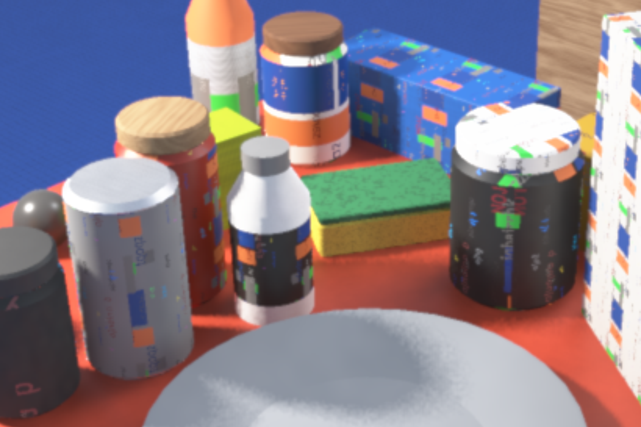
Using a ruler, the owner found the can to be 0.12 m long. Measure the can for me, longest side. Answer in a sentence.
That's given as 0.12 m.

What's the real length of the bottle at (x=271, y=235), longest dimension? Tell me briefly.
0.109 m.

